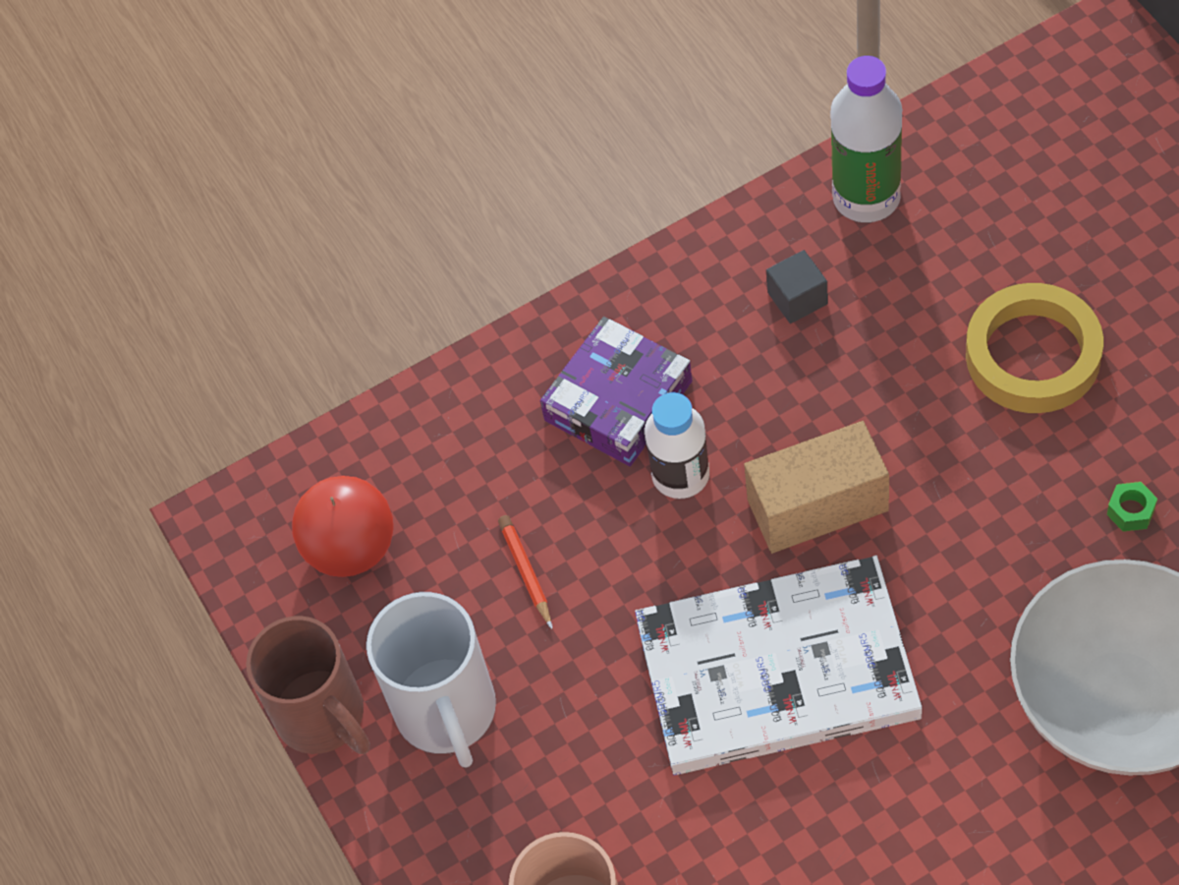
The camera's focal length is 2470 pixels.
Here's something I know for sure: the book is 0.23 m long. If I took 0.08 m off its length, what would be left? 0.15 m.
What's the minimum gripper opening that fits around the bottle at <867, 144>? 0.07 m.
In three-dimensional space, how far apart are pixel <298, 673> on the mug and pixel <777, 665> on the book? 0.45 m.
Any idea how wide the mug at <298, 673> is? 0.08 m.
